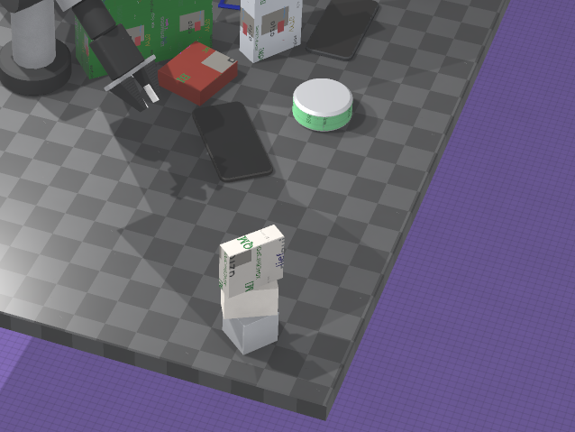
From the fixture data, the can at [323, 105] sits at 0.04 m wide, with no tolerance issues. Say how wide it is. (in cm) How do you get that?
Real span = 4.0 cm, as given
There's nothing to calculate: the width is 4.0 cm.
